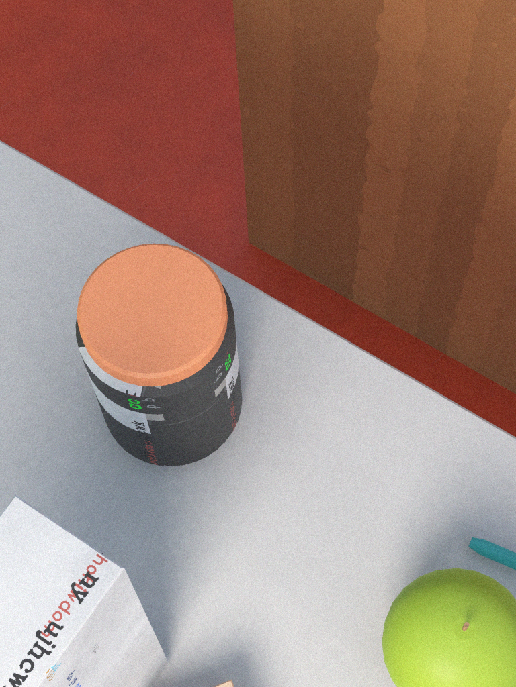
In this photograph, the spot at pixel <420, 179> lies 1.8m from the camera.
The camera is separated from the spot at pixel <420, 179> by 1.8m.
